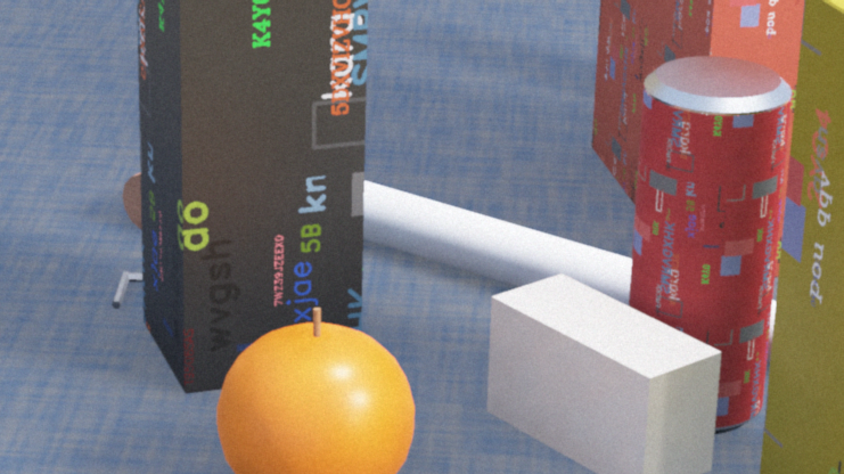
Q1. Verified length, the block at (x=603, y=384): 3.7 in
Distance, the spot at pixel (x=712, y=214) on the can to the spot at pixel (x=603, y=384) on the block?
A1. 2.9 in.

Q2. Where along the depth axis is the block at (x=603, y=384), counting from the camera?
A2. 35 in.

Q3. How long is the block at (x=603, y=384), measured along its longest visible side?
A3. 3.7 in.

